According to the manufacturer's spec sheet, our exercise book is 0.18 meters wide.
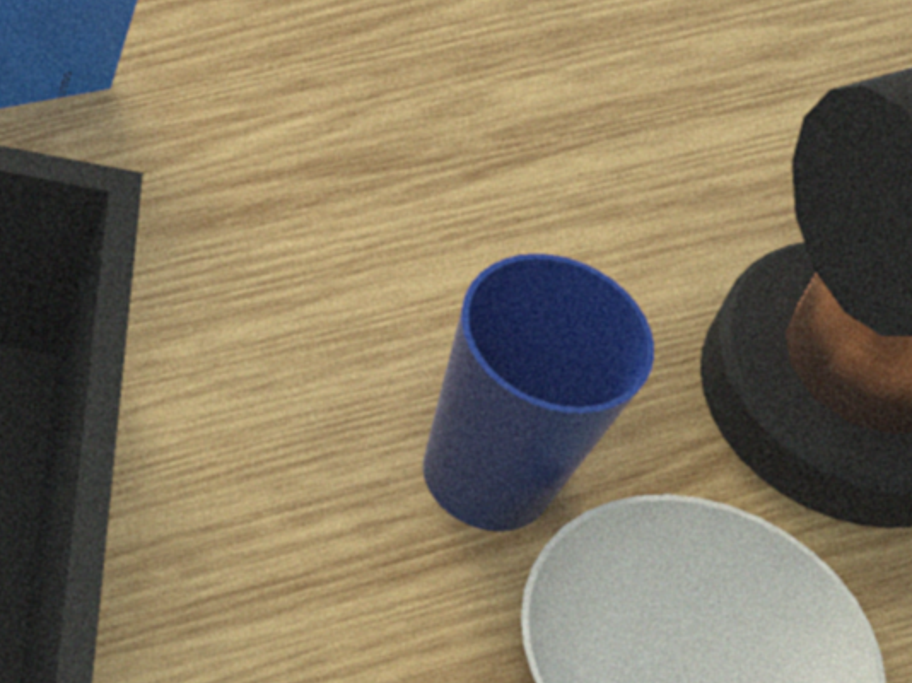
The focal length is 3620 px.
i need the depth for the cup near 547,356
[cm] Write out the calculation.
Actual size ~ 7.5 cm
Edges: (455, 336), (593, 445)
Size in the image = sqrt((593 - 455)**2 + (445 - 336)**2) = 176 px
Depth = focal length * actual size / size in the image = 3620 * 7.5 / 176 = 154.3 cm
